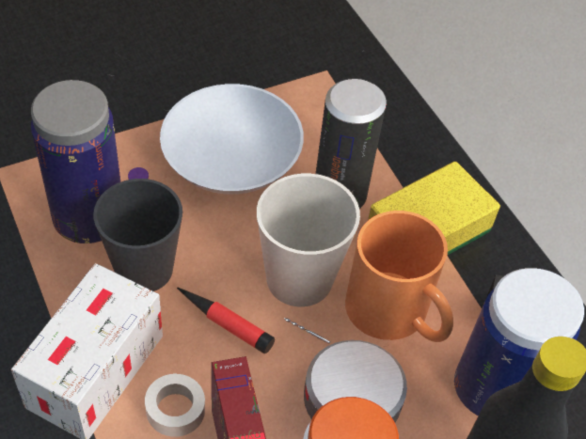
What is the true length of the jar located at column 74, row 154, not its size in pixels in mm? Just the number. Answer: 158
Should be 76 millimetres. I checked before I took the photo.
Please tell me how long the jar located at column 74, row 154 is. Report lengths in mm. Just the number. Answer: 76
